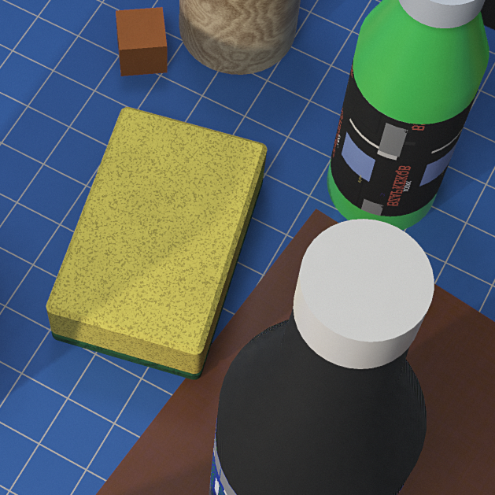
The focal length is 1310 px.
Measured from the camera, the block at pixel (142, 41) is 56.8 cm away.
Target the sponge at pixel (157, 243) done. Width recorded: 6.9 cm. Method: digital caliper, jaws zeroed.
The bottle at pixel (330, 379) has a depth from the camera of 33.1 cm.
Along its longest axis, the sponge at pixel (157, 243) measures 10.7 cm.
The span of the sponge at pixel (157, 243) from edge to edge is 6.9 cm.
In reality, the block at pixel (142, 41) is 2.2 cm wide.
